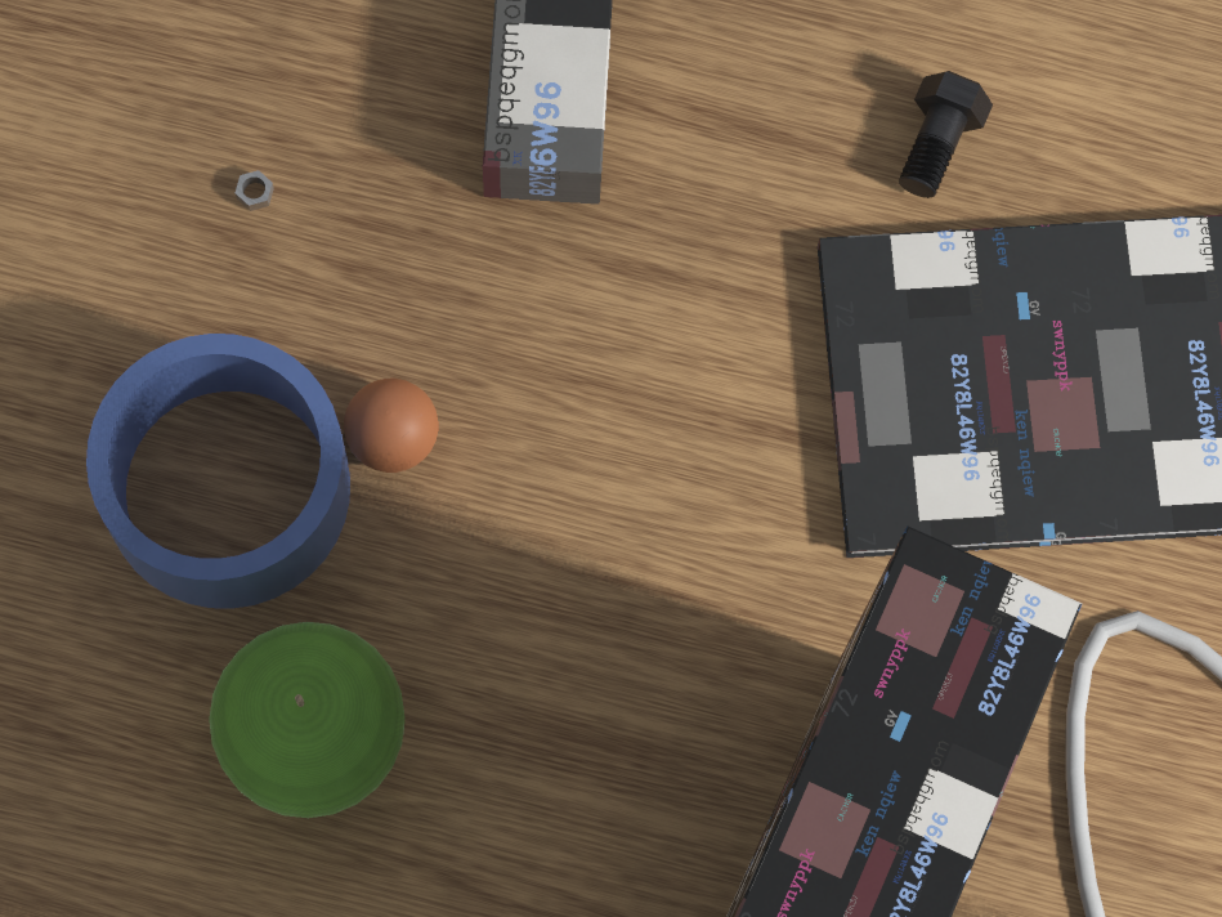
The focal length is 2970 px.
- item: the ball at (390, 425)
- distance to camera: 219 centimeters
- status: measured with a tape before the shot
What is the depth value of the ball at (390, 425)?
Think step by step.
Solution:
Distance ~ 219.0 cm (from the question)
No estimate is needed, so the answer is 219.0 cm.
